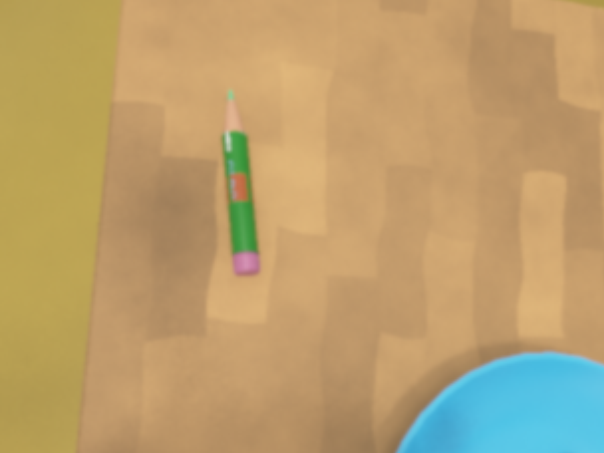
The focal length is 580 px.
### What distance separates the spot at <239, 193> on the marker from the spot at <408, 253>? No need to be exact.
My estimate is 4in.

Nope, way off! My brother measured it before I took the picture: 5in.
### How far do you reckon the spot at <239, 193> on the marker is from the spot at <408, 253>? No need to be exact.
You said it's 5in.

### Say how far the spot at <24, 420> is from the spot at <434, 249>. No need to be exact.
I get 55in.

